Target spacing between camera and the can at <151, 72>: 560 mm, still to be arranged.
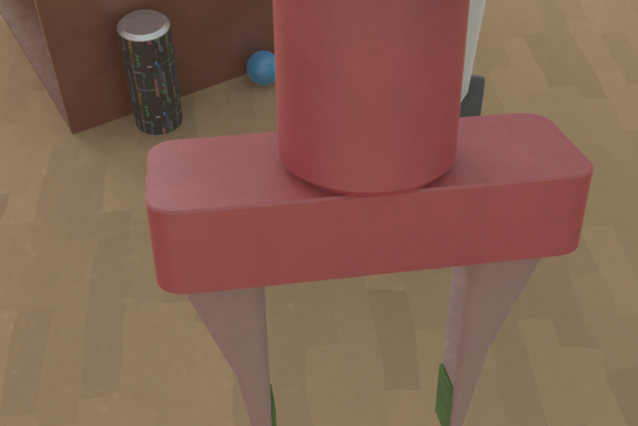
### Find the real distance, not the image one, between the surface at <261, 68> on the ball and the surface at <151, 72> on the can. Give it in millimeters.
approx 151 mm

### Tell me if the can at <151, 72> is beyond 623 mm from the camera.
Yes.

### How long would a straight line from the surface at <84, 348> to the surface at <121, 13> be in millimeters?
The distance is about 348 mm.

